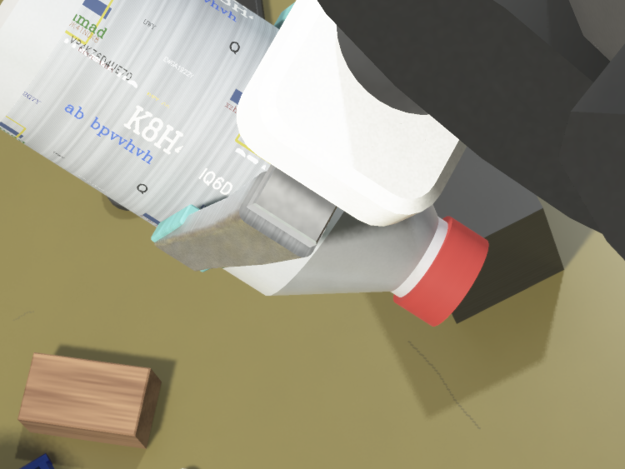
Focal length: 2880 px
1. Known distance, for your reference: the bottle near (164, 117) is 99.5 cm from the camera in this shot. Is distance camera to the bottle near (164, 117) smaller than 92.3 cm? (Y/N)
N
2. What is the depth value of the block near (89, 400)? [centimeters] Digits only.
142.1
